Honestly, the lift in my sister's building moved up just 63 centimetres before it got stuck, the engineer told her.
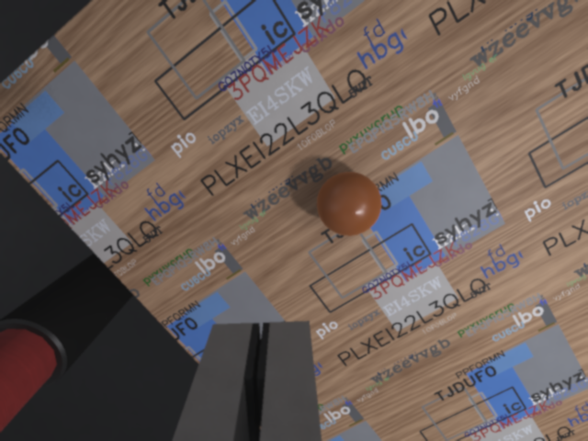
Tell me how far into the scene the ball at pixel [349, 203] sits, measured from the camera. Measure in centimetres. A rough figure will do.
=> 28 centimetres.
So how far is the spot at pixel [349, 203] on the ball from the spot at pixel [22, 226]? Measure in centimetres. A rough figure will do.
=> That's roughly 135 centimetres.
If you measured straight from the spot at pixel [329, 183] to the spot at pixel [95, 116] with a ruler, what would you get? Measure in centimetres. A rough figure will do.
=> The distance is about 22 centimetres.
